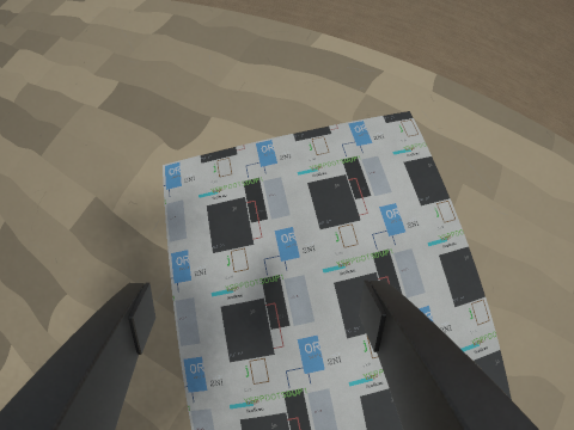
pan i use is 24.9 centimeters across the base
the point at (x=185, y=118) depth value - 30 centimeters
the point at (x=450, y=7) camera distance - 139.5 centimeters
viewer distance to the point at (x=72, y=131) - 30.9 centimeters
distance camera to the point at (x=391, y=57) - 31.4 centimeters
